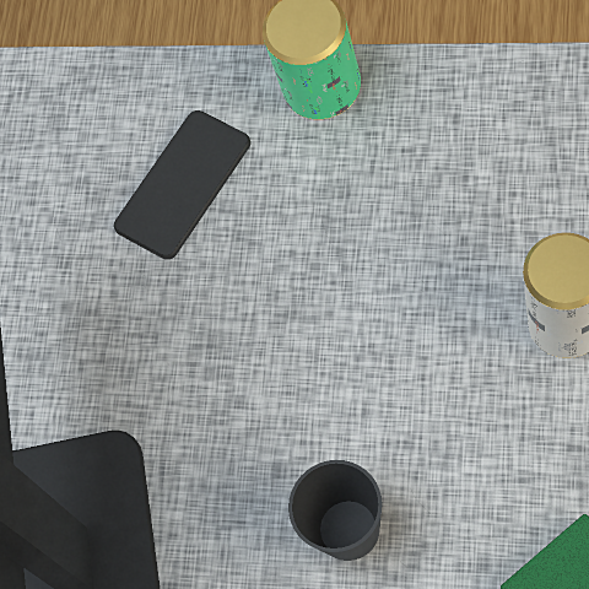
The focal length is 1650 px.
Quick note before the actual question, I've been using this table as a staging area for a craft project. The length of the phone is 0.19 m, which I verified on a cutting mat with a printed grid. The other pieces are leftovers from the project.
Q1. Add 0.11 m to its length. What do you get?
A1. 0.3 m

